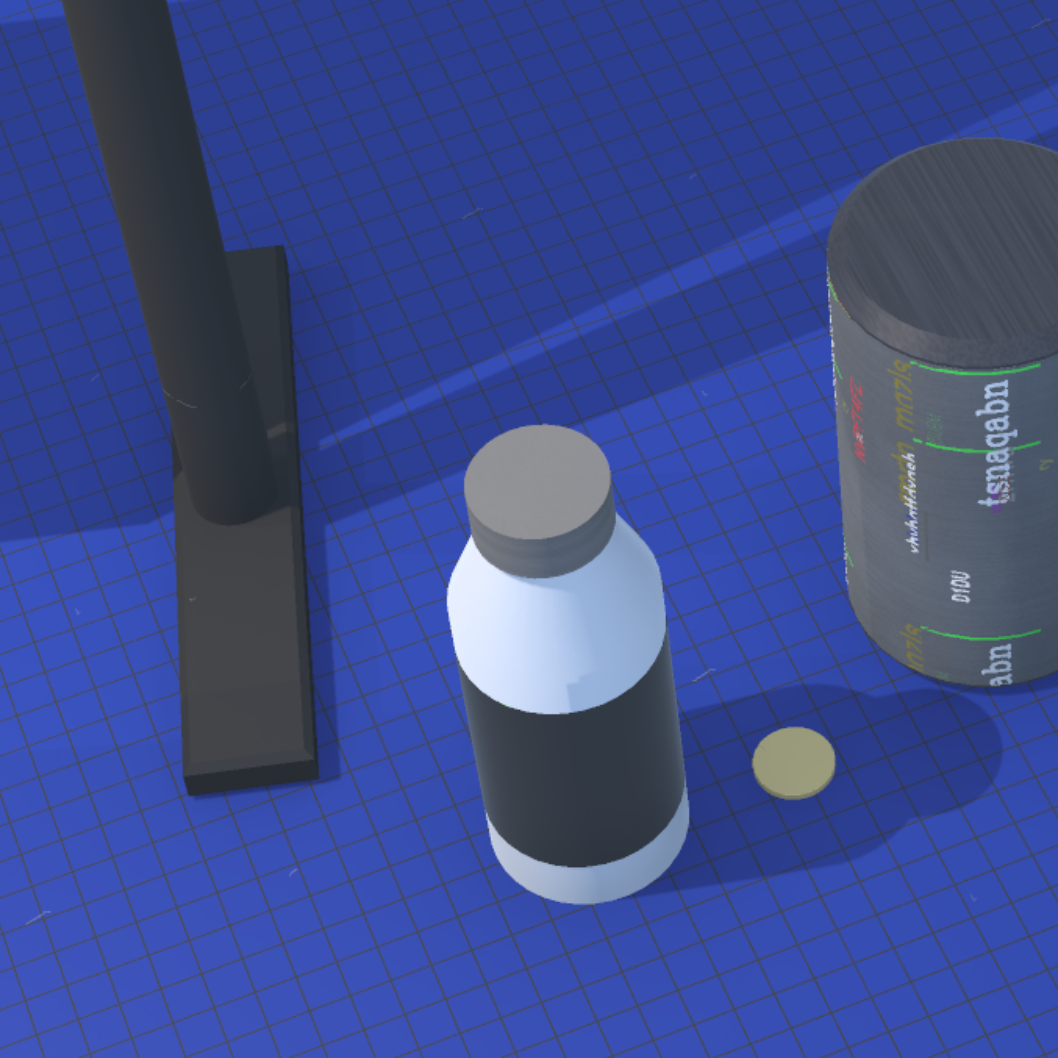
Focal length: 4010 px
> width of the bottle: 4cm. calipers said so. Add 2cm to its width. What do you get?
6cm
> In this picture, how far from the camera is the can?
76.2cm
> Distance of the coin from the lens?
82.4cm
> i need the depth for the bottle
74.8cm
